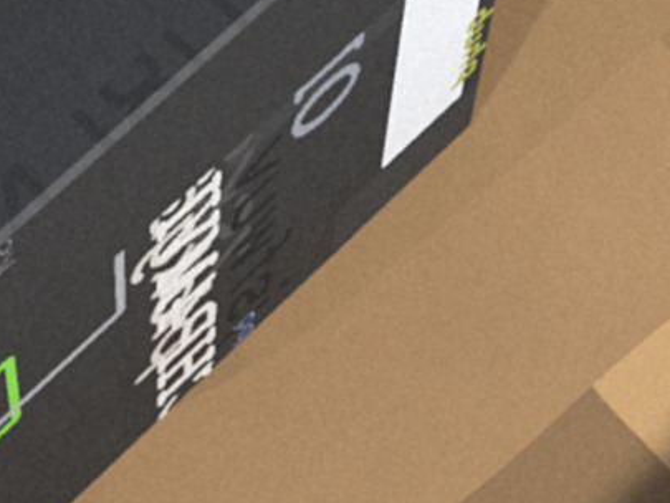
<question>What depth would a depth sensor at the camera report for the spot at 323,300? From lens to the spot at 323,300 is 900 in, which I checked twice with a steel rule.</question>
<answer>900 in can't be right. It looks like about 13.7 in.</answer>
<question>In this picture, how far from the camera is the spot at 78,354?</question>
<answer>It's roughly 11.7 in from the lens.</answer>
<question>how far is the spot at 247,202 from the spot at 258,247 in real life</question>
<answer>I'd say 0.6 in.</answer>
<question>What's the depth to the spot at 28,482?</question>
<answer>Roughly 12.4 in.</answer>
